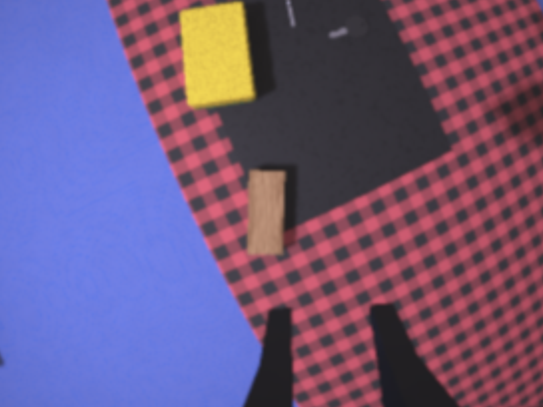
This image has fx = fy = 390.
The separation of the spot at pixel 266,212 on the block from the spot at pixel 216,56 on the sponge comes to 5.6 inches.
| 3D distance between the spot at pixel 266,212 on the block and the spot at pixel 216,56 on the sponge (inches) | 5.6 |
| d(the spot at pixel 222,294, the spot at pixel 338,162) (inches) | 35.1 |
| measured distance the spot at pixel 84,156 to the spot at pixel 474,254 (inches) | 44 |
